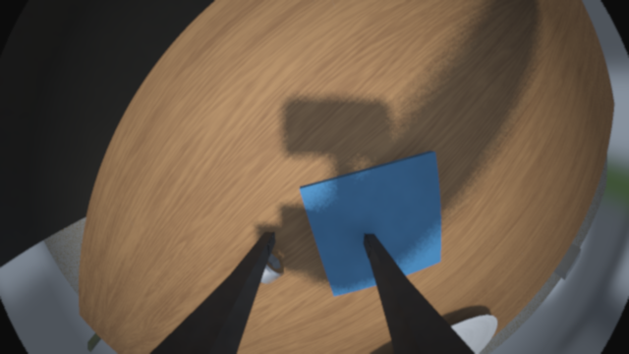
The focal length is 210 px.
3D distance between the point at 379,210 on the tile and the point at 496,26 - 8.9 in.
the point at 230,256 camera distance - 6.2 in.
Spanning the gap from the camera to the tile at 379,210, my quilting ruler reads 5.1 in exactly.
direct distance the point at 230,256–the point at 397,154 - 5.6 in.
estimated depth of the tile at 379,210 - 5.1 in.
